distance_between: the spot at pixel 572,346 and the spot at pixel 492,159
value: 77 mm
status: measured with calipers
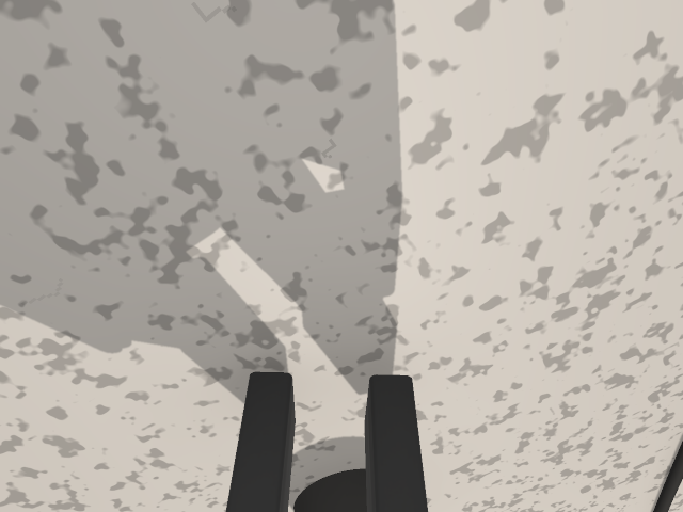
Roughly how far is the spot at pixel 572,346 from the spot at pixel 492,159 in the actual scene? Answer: It comes to 77 mm.
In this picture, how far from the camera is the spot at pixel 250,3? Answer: That's 80 mm.
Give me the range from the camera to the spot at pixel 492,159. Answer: The camera is 106 mm from the spot at pixel 492,159.
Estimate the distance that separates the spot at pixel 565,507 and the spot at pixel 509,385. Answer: Straight line: 108 mm.
